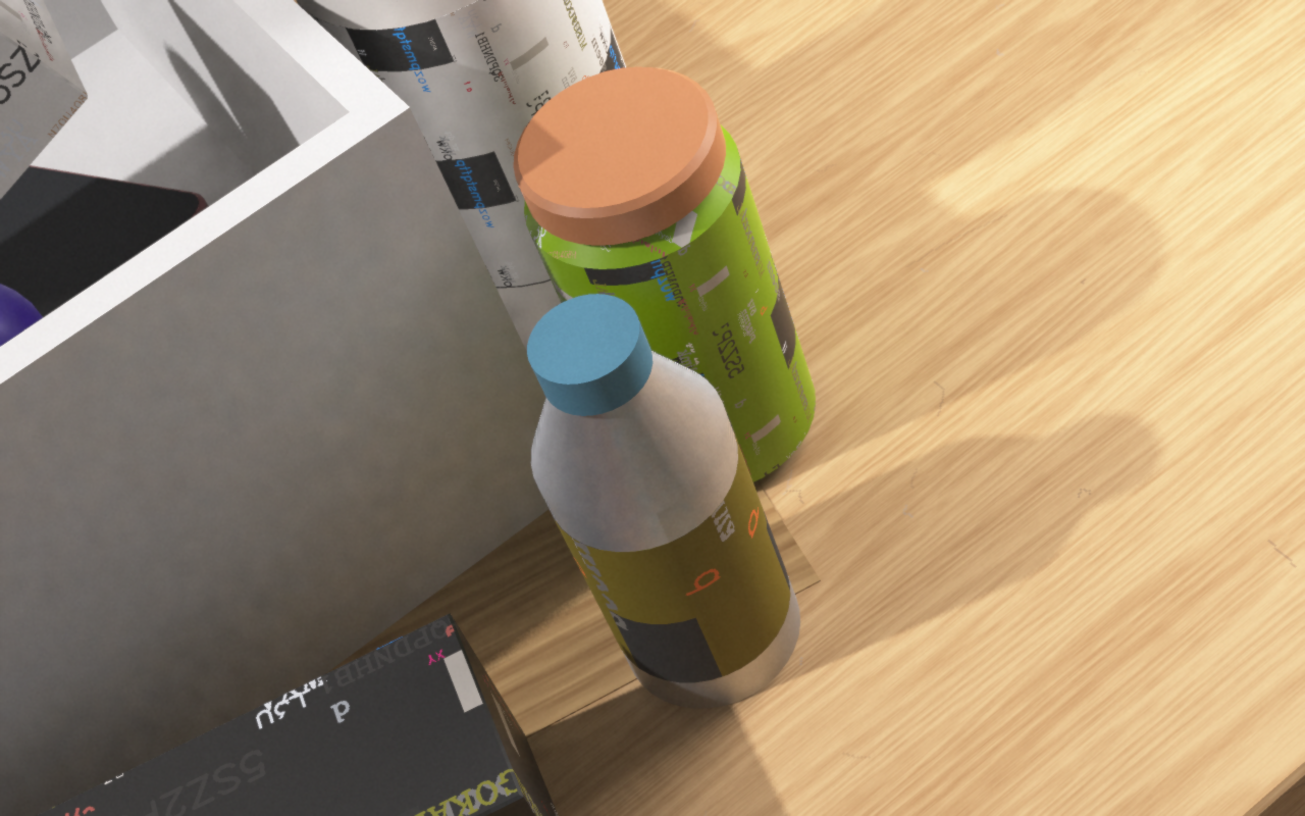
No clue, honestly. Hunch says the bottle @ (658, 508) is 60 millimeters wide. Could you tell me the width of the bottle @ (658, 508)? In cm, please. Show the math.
Distance ≈ 55.4 cm
Edges: (567, 543), (742, 455)
Span in the image = √((742 - 567)² + (543 - 455)²) = 196 px
Focal length ≈ 2040 px
Real span = distance × span in the image / focal length = 55.4 × 196 / 2040 = 5.3 cm
